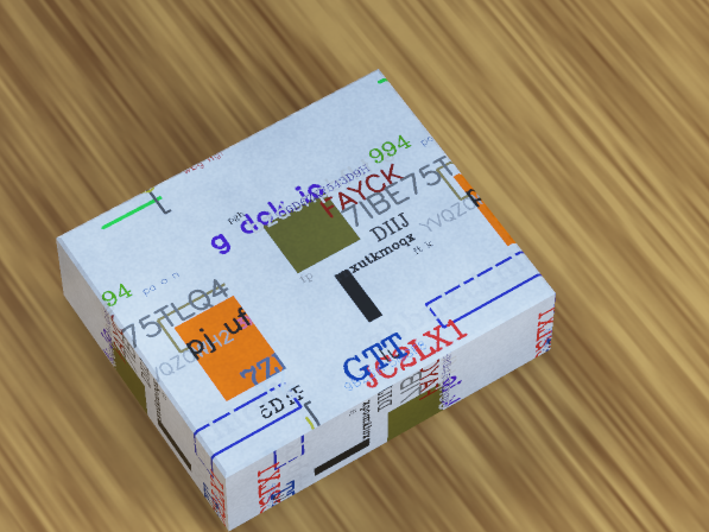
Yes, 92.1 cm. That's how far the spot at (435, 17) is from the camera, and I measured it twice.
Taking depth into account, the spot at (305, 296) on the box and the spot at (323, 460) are 4.1 cm apart.
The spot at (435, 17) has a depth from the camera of 92.1 cm.
